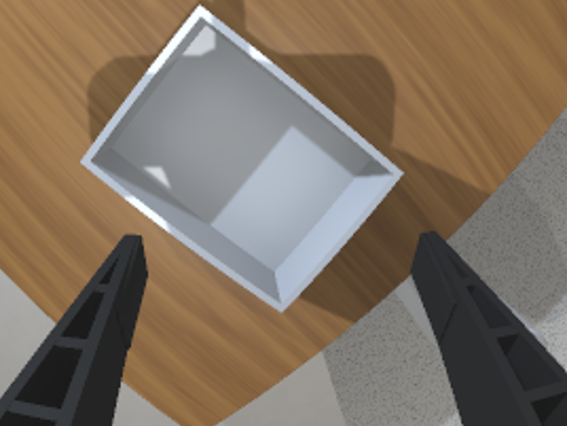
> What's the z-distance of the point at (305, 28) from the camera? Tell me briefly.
30cm, roughly.
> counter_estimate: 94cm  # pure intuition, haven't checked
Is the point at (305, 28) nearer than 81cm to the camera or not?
Yes
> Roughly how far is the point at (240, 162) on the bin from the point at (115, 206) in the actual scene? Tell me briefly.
Approximately 10cm.
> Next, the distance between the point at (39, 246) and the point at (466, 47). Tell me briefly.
About 37cm, straight-line.
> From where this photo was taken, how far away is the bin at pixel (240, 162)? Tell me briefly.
Around 32cm.
